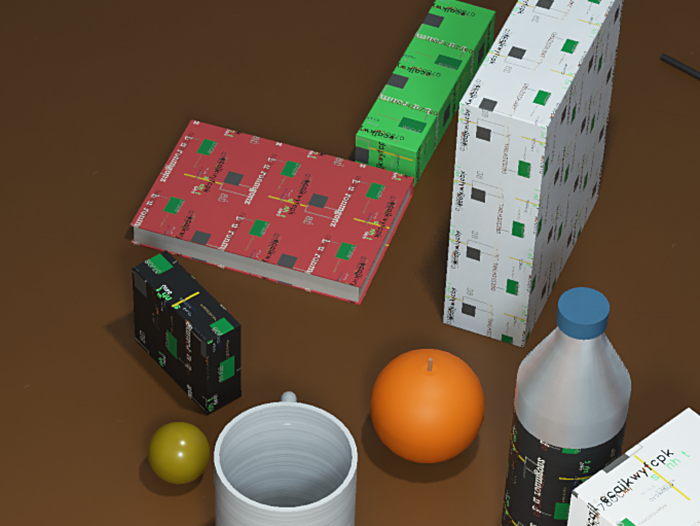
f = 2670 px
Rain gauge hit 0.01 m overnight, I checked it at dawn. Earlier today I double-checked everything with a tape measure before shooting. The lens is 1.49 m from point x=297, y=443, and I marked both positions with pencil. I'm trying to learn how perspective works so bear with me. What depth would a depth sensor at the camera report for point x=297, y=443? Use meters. The depth is 1.49 m.
